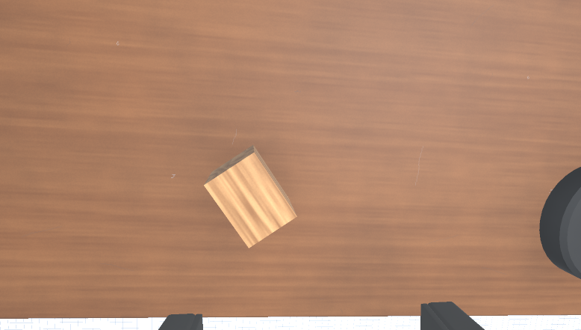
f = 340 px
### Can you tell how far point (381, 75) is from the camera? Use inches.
Around 9in

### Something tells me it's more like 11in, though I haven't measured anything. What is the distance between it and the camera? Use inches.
Around 9in

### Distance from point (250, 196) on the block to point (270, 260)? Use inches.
Around 2.8in

